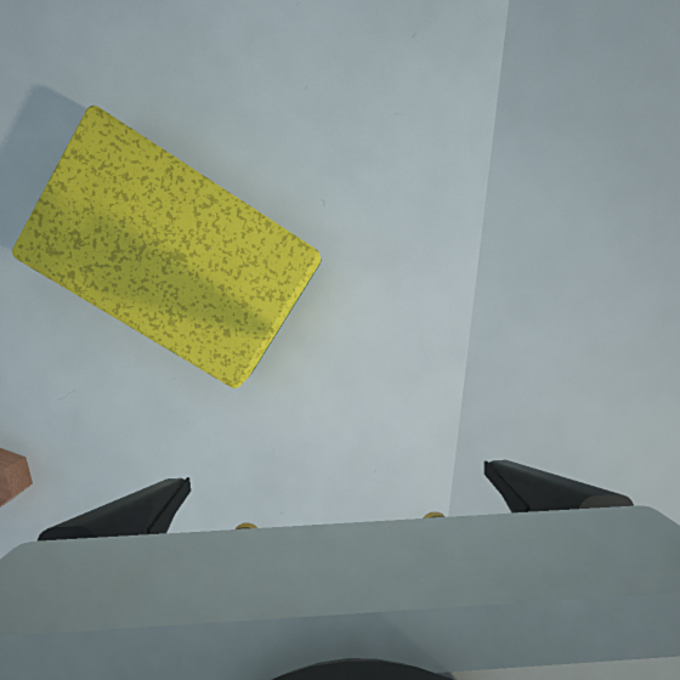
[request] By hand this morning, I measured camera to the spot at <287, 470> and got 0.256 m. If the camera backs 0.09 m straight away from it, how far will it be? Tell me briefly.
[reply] Going by the figure you gave, it's 0.346 m.
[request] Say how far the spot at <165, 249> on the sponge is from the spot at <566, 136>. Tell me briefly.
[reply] Straight-line distance, the spot at <165, 249> on the sponge to the spot at <566, 136>: 0.252 m.
